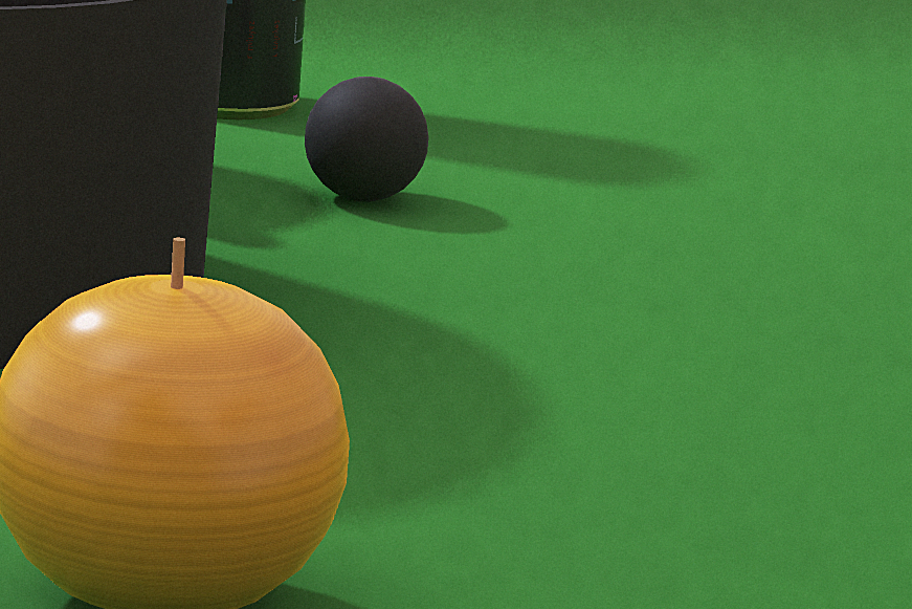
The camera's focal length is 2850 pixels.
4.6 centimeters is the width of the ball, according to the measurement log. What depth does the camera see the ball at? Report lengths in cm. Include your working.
Physical size ≈ 4.6 cm (from the question)
Edge pixels: (305, 138), (427, 138)
Size in pixels = 427 - 305 = 122 px
Distance = focal length · physical size / size in pixels = 2850 · 4.6 / 122 = 107.5 cm
